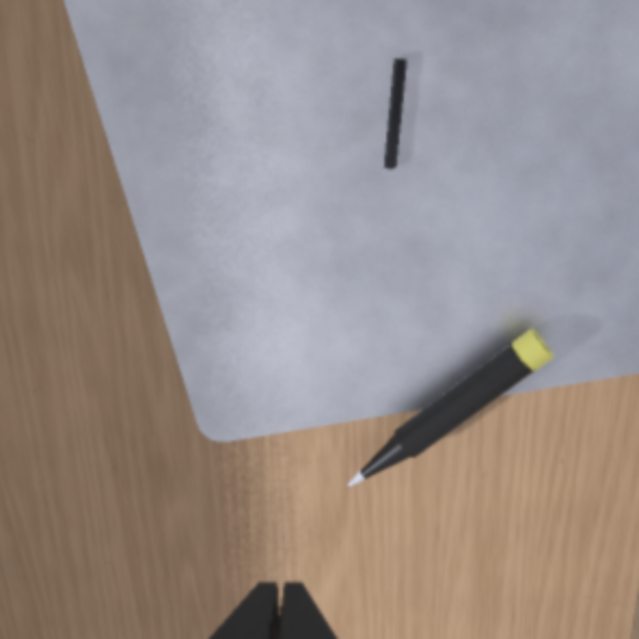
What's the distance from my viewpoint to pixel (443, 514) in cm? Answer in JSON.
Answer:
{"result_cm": 45}
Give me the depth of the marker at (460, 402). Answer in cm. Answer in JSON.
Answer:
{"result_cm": 39}
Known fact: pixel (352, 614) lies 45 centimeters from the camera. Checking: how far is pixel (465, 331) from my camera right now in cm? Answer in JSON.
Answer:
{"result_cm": 37}
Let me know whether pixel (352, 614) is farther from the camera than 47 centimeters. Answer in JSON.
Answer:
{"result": false}
